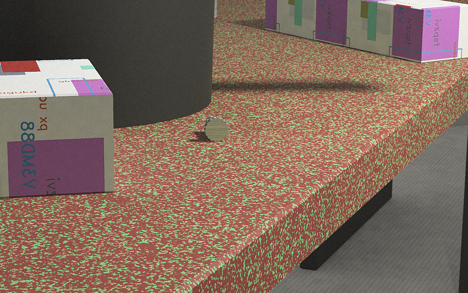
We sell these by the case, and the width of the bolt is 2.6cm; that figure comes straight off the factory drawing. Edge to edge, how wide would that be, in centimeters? Based on your figure, 2.6cm.
